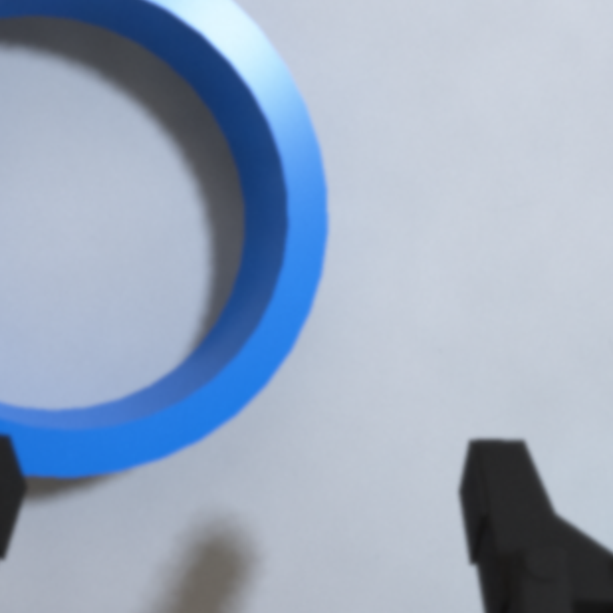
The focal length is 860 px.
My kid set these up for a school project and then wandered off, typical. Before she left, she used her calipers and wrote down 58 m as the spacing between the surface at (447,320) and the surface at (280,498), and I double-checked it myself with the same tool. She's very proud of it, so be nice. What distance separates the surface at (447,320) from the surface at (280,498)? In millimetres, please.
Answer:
It looks closer to 58 mm, so I'd double-check that 58 m.
